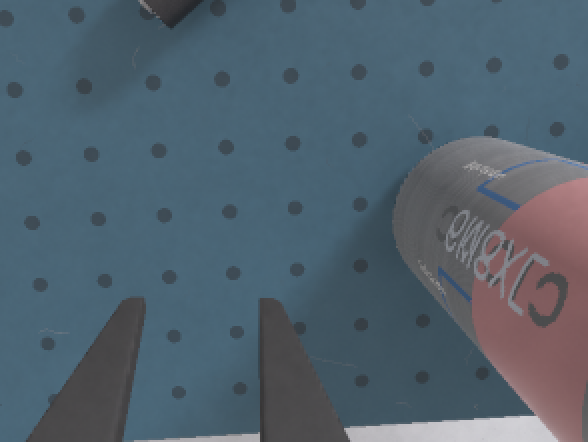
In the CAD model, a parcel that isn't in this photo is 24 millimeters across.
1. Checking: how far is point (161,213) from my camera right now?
177 millimeters
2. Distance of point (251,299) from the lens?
190 millimeters
